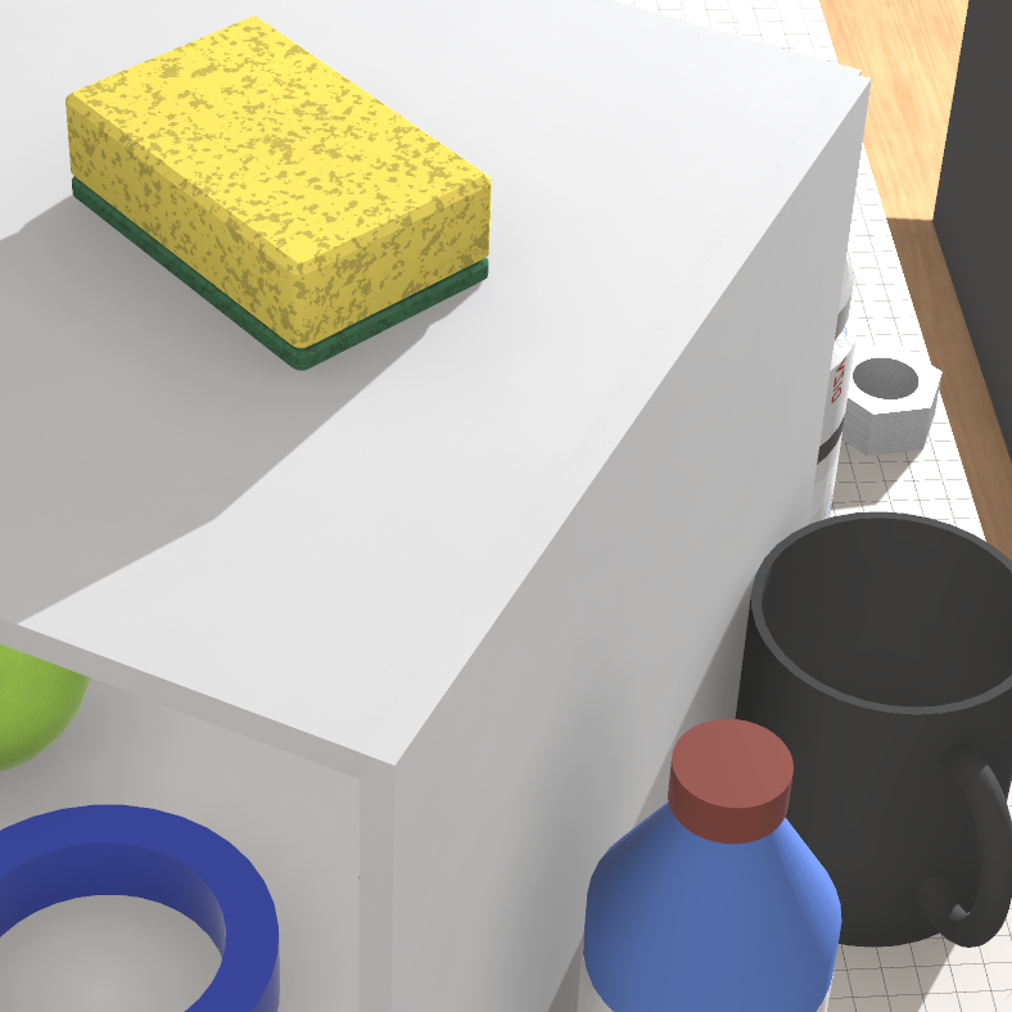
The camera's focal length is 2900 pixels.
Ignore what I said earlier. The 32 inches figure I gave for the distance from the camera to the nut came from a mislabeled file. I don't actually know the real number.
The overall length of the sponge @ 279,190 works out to 4 inches.
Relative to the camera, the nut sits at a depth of 42.2 inches.
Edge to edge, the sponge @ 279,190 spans 2.7 inches.
